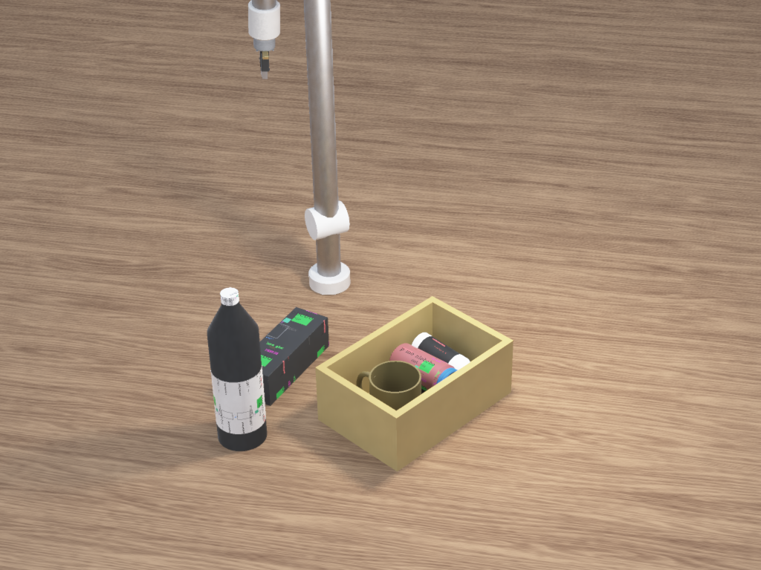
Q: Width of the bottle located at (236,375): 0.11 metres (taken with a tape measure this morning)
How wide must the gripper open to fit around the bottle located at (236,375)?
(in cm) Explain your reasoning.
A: Actual size ≈ 11.0 cm (as stated)
Answer: 11.0 cm
